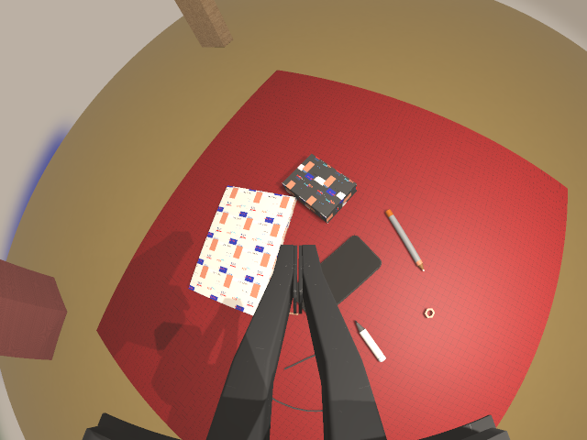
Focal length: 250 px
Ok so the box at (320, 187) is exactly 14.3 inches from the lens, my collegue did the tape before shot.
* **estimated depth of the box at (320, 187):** 14.3 inches
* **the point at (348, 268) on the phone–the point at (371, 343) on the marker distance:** 4.2 inches
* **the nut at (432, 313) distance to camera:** 11.1 inches
